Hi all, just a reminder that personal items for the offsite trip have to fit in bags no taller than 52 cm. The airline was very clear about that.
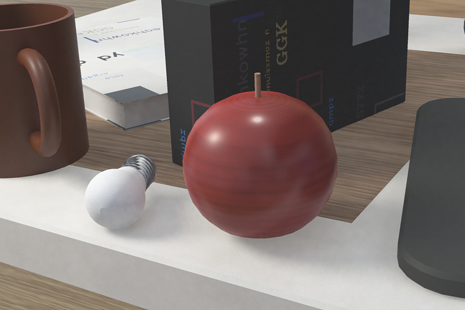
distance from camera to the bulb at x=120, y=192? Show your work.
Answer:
Actual size ≈ 2.5 cm
Endpoints: (92, 179), (145, 199)
Apparent size = √((145 − 92)² + (199 − 179)²) = 57 px
Focal length ≈ 790 px
Depth = focal length × actual size ÷ apparent size = 790 × 2.5 ÷ 57 = 34.6 cm
